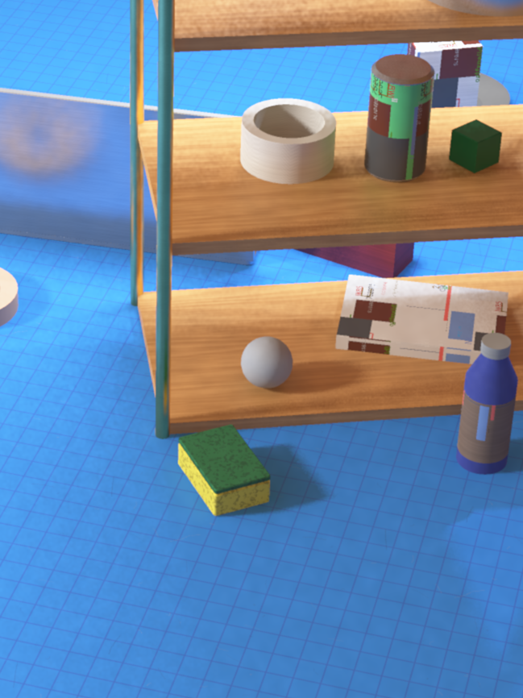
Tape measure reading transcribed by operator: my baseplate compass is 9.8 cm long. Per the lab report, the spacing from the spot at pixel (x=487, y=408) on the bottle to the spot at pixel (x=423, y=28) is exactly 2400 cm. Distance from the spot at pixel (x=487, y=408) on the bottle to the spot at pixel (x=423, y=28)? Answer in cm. That 2400 cm doesn't fit this picture. I'd estimate 40 cm.
